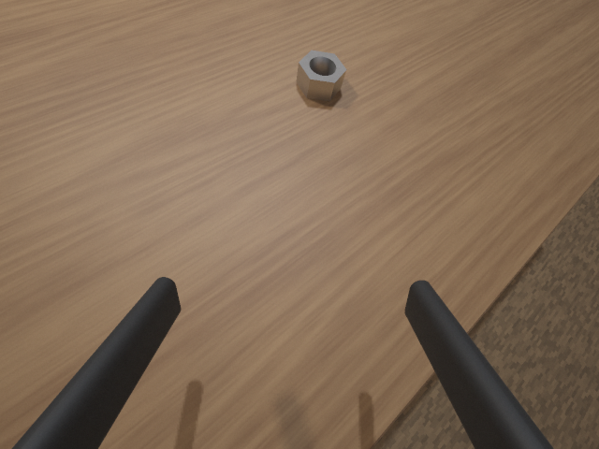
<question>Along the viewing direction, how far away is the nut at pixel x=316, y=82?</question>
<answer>22.7 cm</answer>
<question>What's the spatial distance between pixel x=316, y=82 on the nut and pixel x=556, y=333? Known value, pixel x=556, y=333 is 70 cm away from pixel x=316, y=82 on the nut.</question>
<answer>70 cm</answer>
